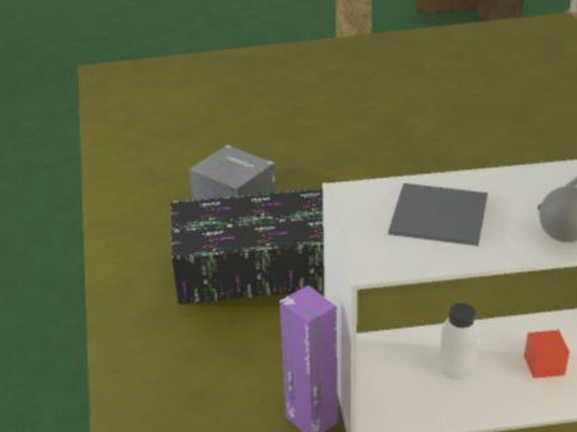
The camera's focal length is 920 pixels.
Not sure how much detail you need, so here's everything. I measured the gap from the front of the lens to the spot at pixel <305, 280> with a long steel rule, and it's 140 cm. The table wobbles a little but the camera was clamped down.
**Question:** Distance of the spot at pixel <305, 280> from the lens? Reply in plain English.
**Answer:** The distance from the camera to the spot at pixel <305, 280> is 140 cm.

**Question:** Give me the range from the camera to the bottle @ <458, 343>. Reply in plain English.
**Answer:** The distance from the camera to the bottle @ <458, 343> is 119.9 cm.

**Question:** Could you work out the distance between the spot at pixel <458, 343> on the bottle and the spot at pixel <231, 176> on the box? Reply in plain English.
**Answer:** Taking depth into account, the spot at pixel <458, 343> on the bottle and the spot at pixel <231, 176> on the box are 52.5 cm apart.

